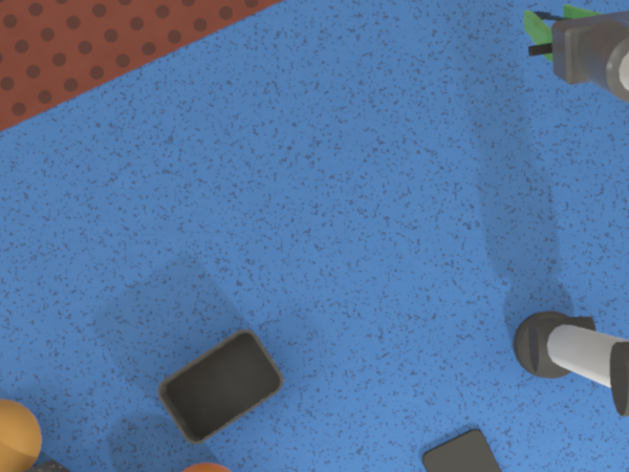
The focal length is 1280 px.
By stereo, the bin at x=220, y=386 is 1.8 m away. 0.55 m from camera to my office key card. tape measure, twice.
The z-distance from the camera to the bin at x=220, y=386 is 1.8 m.
